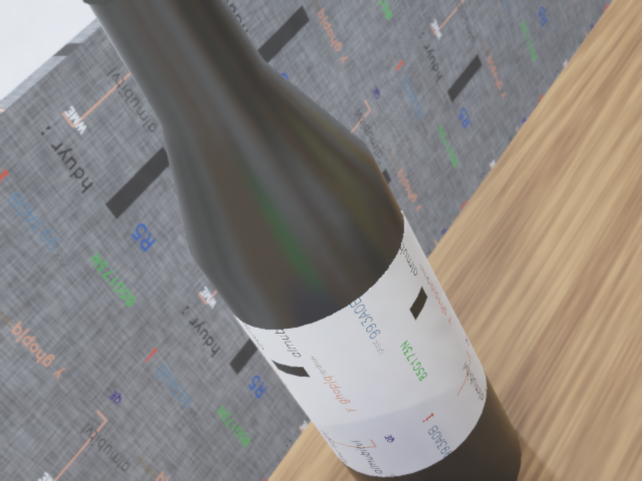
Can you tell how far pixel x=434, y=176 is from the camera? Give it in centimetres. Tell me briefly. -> About 85.4 cm from the camera.
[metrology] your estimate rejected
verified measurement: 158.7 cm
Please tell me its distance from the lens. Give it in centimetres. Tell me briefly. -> Using the given value, 158.7 cm.
